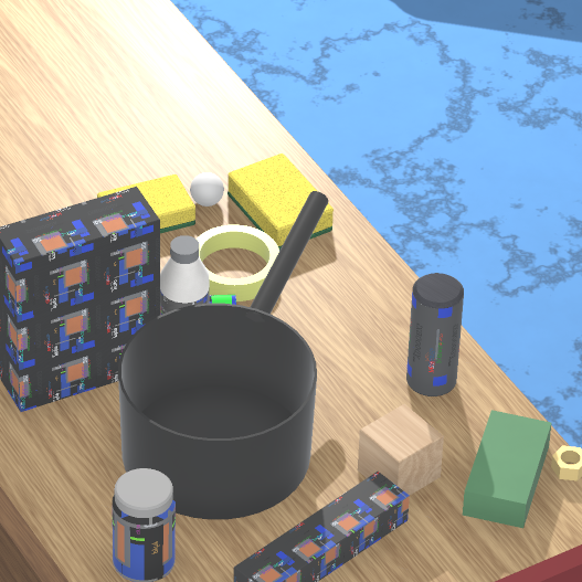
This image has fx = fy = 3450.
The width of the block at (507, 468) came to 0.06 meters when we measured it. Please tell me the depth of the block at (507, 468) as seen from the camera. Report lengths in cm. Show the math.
Actual size = 6.0 cm (as stated)
Edge pixels: (475, 459), (538, 478)
Size in the image = sqrt((538 - 475)^2 + (478 - 459)^2) = 66 px
Distance from the camera = focal length * actual size / size in the image = 3450 * 6.0 / 66 = 313.6 cm
